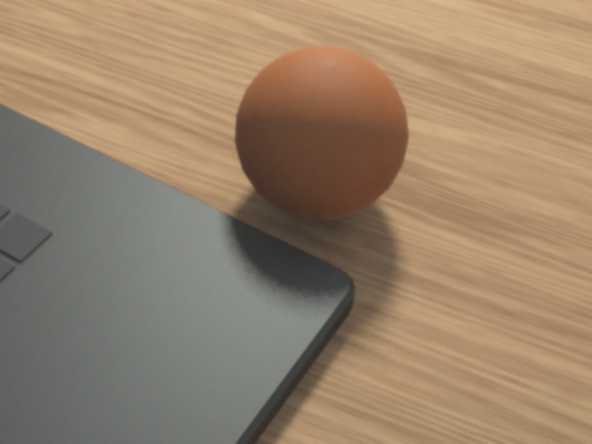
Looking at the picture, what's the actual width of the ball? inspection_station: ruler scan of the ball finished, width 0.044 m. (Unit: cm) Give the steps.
True size ~ 4.4 cm (your figure)
Answer: 4.4 cm
